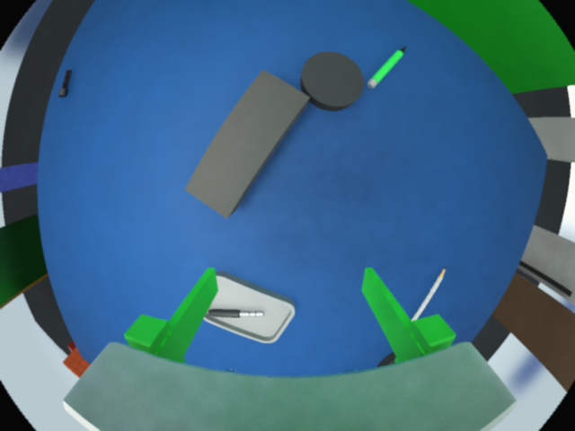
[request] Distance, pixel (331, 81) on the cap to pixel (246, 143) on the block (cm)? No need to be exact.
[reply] Straight line: 10 centimeters.
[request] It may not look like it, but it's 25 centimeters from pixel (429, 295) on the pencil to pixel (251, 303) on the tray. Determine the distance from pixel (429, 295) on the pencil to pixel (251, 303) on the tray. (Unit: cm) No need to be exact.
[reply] Straight line: 25 centimeters.
